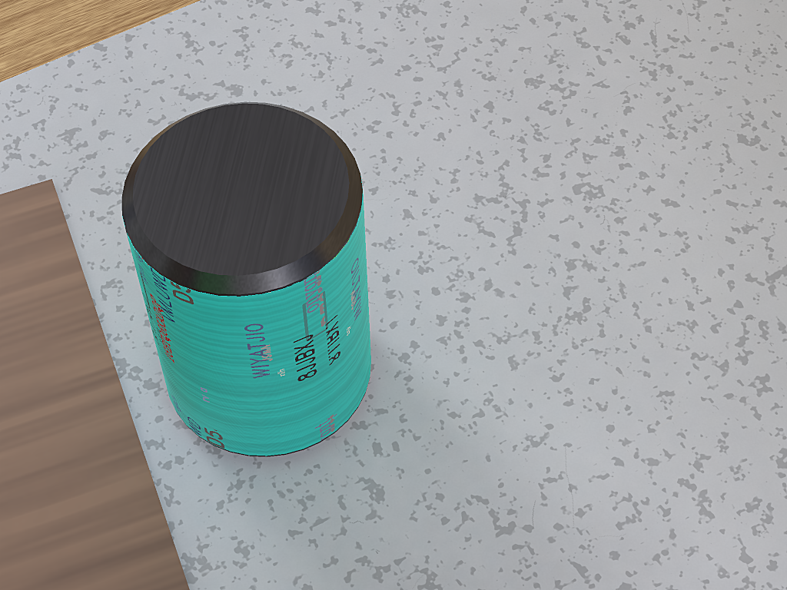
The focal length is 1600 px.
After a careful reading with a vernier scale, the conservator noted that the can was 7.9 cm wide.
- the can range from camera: 51.8 cm.
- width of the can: 7.9 cm.
